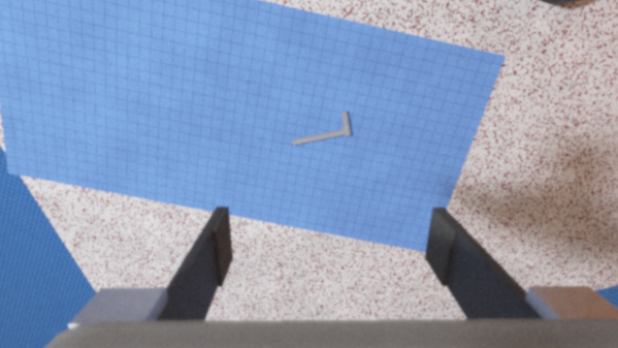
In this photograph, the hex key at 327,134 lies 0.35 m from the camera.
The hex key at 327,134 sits 0.35 m from the camera.
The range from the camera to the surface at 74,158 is 0.37 m.
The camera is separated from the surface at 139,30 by 0.33 m.
